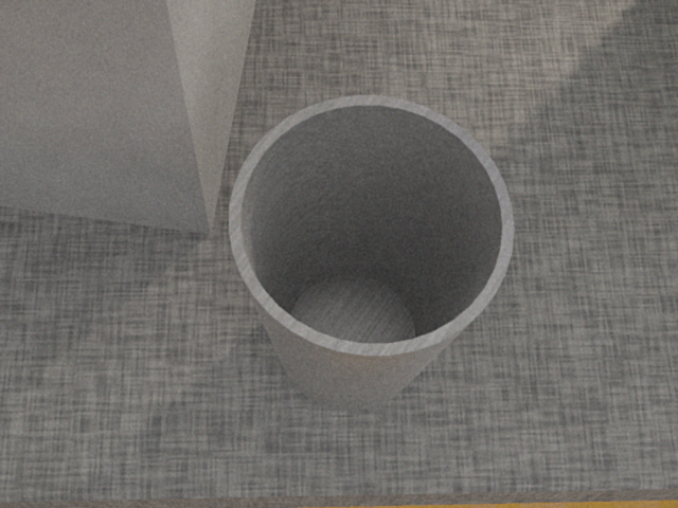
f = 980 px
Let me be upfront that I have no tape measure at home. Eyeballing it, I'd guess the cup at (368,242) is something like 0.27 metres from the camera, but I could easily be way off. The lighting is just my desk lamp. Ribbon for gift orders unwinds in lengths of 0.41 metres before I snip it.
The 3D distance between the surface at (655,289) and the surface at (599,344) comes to 0.03 metres.
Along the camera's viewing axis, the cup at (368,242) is 0.32 metres out.
